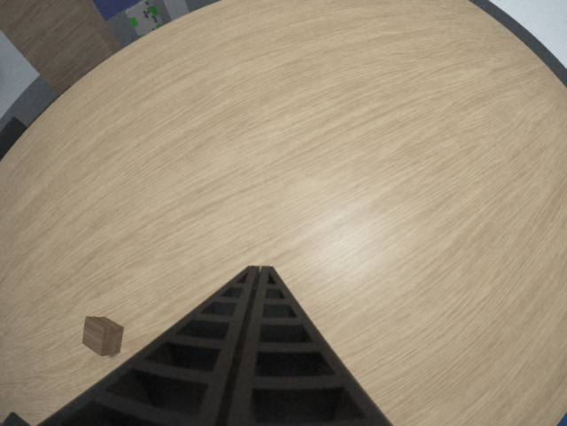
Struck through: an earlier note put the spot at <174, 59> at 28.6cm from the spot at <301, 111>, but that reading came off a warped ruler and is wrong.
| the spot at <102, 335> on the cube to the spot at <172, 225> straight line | 13.5cm |
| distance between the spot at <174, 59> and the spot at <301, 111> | 25.4cm |
